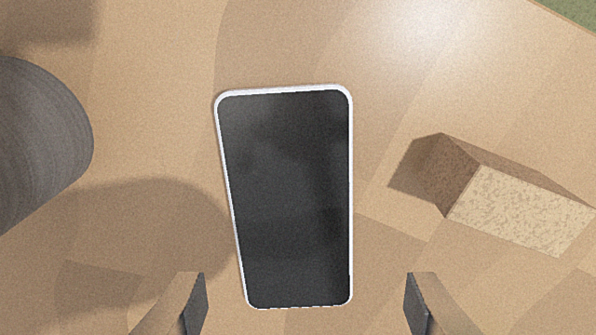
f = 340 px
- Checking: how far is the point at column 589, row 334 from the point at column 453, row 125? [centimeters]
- 21.2cm.
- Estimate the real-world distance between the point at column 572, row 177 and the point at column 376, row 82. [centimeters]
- 13.5cm.
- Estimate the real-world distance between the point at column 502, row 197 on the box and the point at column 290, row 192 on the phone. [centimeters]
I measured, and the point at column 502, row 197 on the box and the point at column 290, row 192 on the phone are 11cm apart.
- 11cm.
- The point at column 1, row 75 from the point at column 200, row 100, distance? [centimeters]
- 9cm.
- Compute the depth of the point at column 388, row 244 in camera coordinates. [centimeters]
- 23.1cm.
